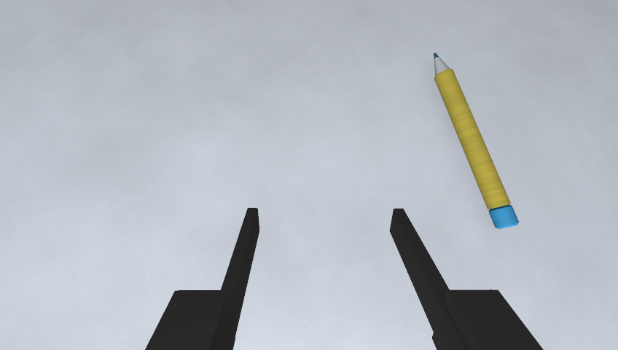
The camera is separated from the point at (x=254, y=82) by 15.5 cm.
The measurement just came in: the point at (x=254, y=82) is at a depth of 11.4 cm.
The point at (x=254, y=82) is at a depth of 11.4 cm.
